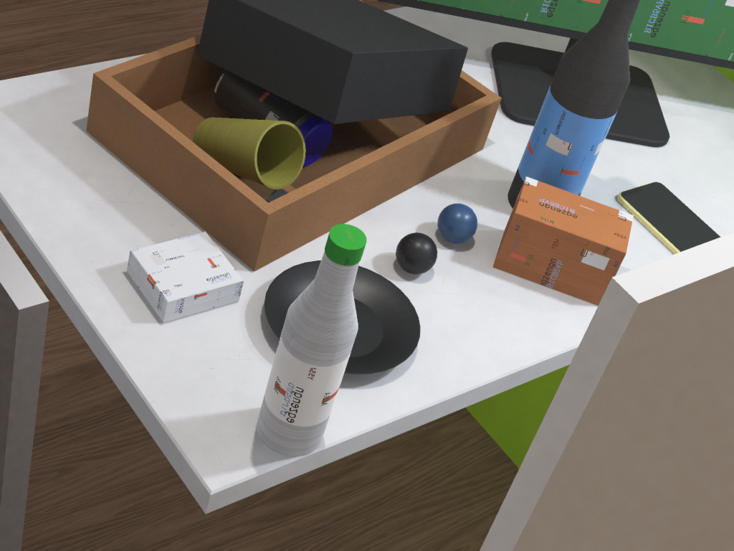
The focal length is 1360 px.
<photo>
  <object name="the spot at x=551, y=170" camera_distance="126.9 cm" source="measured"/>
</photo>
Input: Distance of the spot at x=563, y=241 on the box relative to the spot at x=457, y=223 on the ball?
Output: Approx. 9.8 cm
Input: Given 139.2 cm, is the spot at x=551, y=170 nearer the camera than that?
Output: Yes
